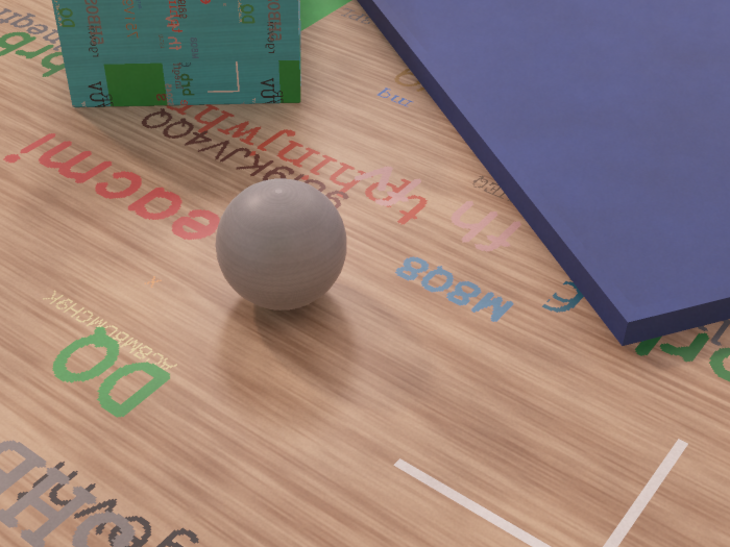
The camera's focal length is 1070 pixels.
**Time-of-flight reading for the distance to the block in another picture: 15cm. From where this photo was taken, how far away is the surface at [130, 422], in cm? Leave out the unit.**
31.6

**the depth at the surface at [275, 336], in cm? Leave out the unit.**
34.5

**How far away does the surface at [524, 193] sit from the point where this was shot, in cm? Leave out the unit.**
39

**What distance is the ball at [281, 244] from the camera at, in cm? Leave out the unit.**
32.6

